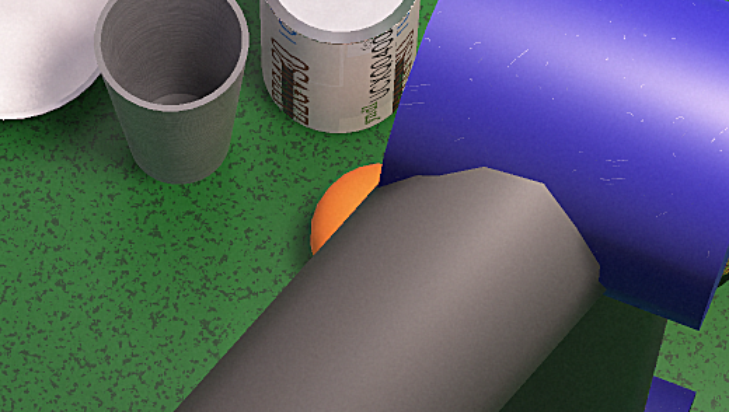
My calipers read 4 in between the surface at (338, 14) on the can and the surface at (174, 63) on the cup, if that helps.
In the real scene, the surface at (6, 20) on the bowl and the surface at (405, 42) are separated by 7.6 in, point to point.
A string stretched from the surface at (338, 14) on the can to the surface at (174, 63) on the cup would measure 4 in.
